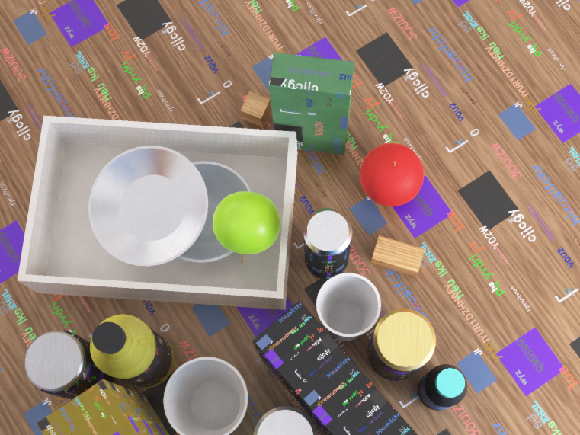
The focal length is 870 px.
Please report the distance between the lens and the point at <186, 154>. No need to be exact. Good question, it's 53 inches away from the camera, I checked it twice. 53 inches
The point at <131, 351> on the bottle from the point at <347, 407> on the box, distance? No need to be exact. 11 inches
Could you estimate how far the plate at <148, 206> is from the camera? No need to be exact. 50 inches
